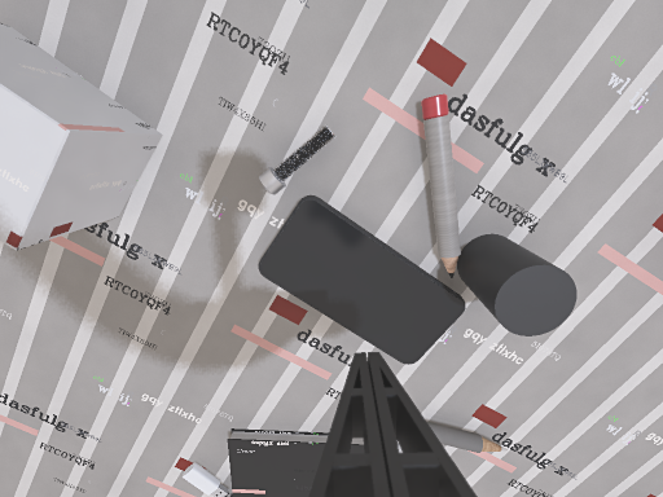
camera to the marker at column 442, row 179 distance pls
0.196m.

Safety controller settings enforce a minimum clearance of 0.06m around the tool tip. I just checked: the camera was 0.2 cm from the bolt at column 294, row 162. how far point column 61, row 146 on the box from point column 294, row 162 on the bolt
0.111m.

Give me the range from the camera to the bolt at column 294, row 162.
I think there's been a mix-up: it looks like 0.198m, not 0.2 cm.

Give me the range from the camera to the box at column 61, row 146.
0.137m.

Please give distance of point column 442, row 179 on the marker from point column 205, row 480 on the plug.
0.324m.

